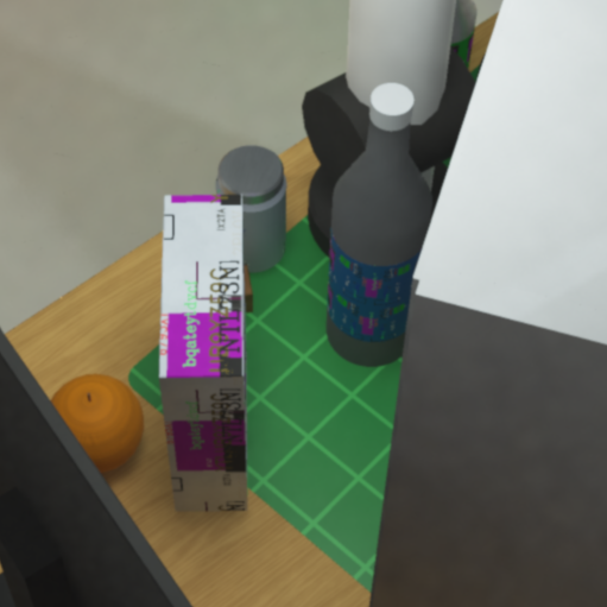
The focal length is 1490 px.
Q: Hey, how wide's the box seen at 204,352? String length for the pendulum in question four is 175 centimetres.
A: 5.9 centimetres
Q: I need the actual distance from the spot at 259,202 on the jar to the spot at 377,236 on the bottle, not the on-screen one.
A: 15.5 centimetres
